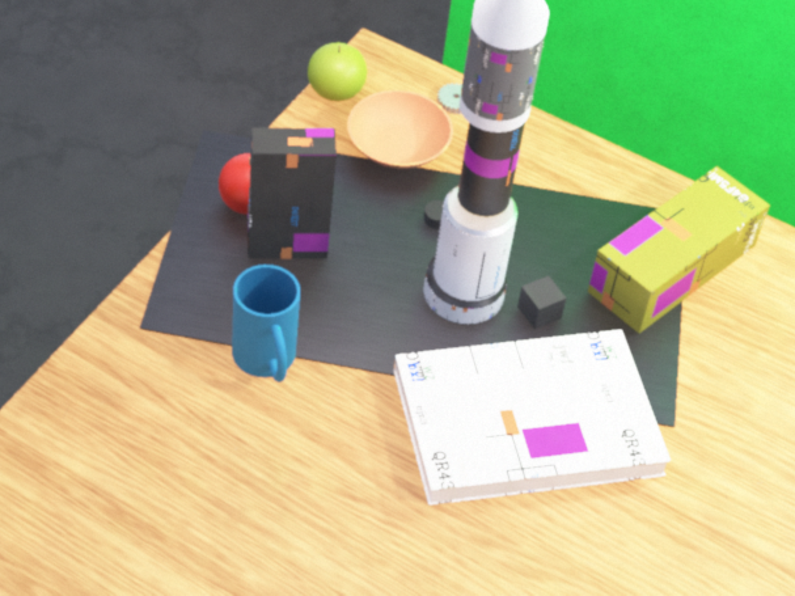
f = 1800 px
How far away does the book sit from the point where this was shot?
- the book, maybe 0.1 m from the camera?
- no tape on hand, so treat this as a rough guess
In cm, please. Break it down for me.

True span ≈ 24.2 cm
Edge pixels: (411, 430), (647, 401)
Span in pixels = sqrt((647 - 411)^2 + (430 - 401)^2) = 238 px
Distance = focal length * true span / span in pixels = 1800 * 24.2 / 238 = 183.0 cm
